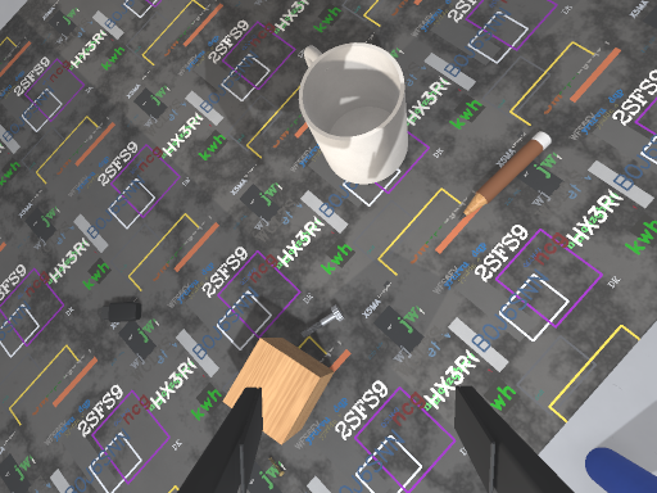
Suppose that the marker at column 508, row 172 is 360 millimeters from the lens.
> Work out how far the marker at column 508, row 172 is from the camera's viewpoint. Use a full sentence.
The marker at column 508, row 172 is at a depth of 360 millimeters.
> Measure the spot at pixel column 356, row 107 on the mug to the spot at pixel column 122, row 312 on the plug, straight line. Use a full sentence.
The distance from the spot at pixel column 356, row 107 on the mug to the spot at pixel column 122, row 312 on the plug is 296 millimeters.
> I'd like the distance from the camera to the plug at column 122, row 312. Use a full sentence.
Seen from the camera, the plug at column 122, row 312 lies at a depth of 411 millimeters.
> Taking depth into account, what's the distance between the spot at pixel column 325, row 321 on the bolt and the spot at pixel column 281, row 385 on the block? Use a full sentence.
Taking depth into account, the spot at pixel column 325, row 321 on the bolt and the spot at pixel column 281, row 385 on the block are 71 millimeters apart.
